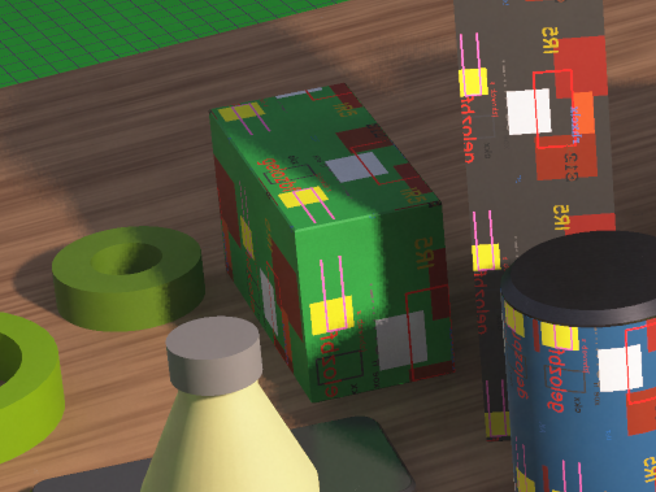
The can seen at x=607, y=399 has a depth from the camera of 1309 mm.
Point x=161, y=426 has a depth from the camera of 1479 mm.
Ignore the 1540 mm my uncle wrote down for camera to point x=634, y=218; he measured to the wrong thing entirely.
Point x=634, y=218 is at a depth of 1617 mm.
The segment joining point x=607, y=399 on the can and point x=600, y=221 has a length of 111 mm.
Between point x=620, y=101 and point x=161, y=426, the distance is 360 mm.
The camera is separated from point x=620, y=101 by 1735 mm.
